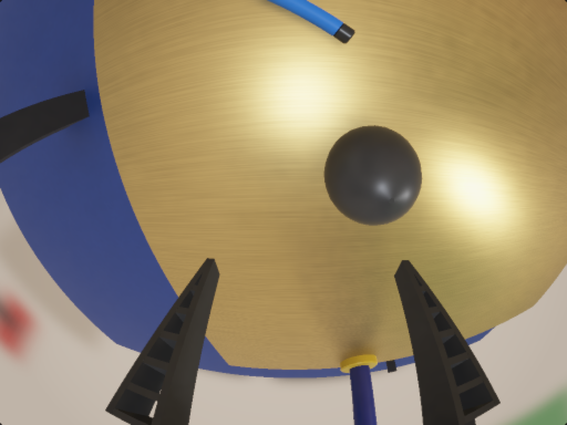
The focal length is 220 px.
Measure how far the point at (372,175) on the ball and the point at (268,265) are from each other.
About 0.16 m apart.
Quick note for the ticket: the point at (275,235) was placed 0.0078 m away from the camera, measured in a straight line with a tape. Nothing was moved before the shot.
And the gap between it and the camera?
I think there's been a mix-up: it looks like 0.21 m, not 0.0078 m.
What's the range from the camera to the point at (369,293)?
Close to 0.26 m.
